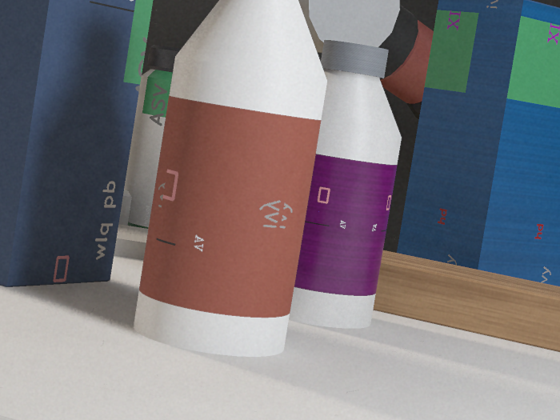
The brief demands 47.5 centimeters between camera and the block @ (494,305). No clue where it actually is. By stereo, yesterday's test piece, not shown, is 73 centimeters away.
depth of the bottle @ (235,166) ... 47.6 centimeters.
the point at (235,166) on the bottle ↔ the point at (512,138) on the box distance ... 25 centimeters.
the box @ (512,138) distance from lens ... 68.3 centimeters.
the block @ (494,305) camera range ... 62.1 centimeters.
